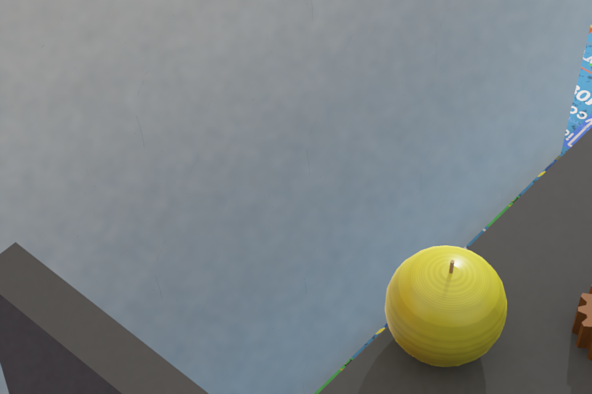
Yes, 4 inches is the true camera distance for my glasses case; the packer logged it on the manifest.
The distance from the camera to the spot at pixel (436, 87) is 62.9 inches.
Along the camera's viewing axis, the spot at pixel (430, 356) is 31.4 inches out.
